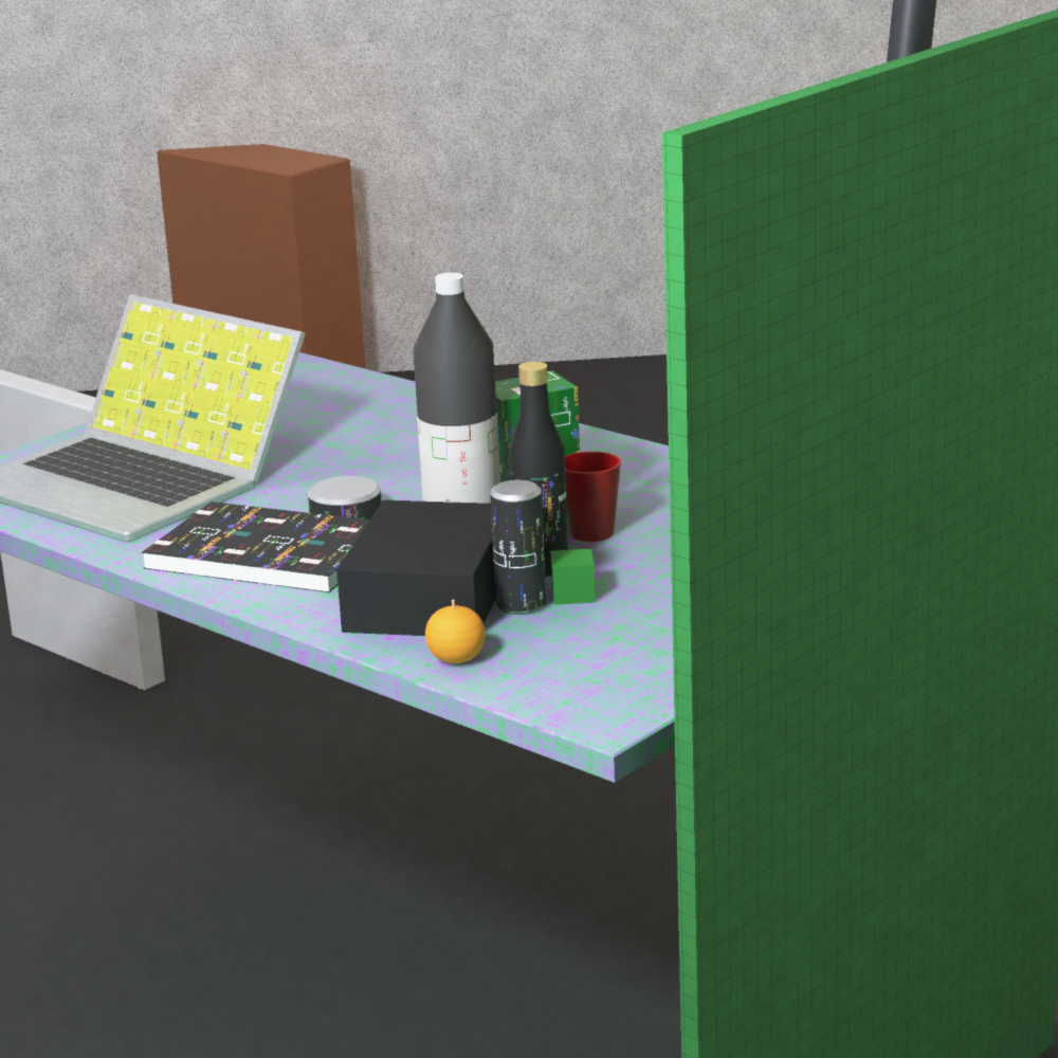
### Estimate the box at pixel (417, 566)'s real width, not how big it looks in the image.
about 0.5 feet

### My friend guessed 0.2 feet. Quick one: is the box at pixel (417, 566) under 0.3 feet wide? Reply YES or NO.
NO

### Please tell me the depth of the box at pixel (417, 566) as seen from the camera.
about 7.7 feet

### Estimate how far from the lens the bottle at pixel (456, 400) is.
about 8.1 feet

